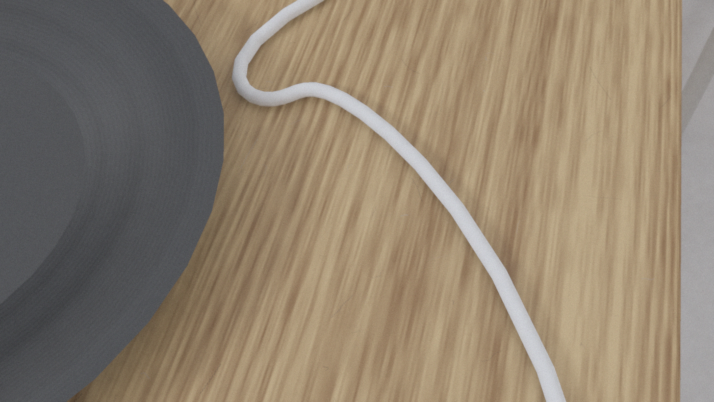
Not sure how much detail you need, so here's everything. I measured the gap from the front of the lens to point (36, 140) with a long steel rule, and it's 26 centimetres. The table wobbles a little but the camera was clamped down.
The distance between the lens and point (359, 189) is 25.5 centimetres.
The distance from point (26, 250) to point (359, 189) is 10.2 centimetres.
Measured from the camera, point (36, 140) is 26 centimetres away.
